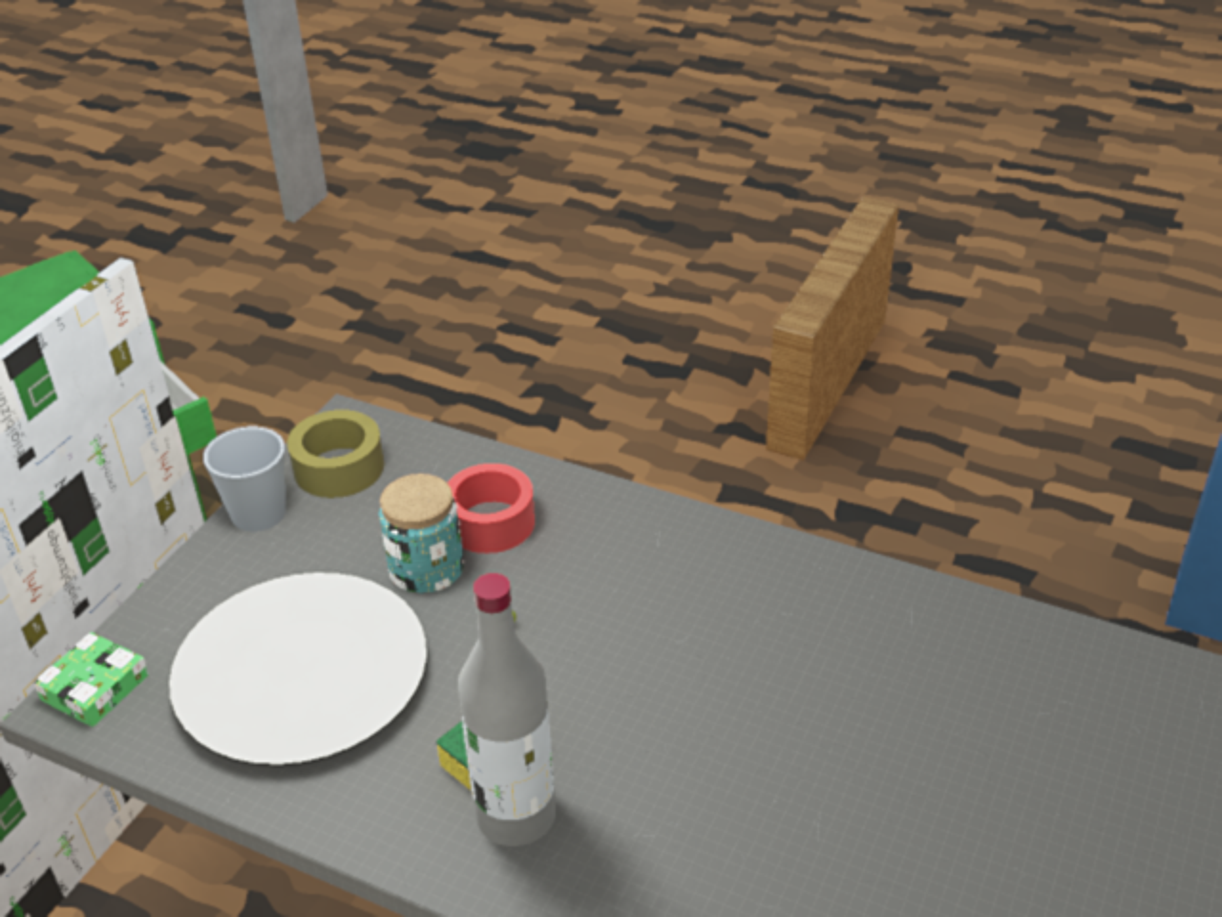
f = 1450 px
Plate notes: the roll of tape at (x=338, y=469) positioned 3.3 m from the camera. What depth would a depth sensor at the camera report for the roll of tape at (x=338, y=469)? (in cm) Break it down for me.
Depth = 330.0 cm (your figure)
There's nothing to calculate: the depth is 330.0 cm.
